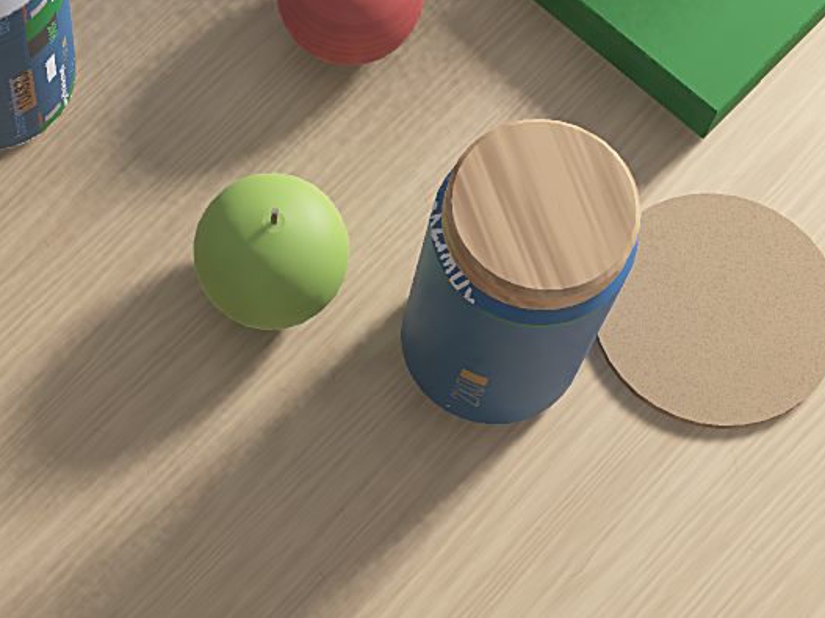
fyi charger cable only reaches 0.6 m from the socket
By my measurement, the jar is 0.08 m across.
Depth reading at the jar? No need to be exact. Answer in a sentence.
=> It's 0.8 m away.
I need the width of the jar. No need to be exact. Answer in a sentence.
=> It's 0.08 m.
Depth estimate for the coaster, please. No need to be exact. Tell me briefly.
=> Depth: 0.95 m.
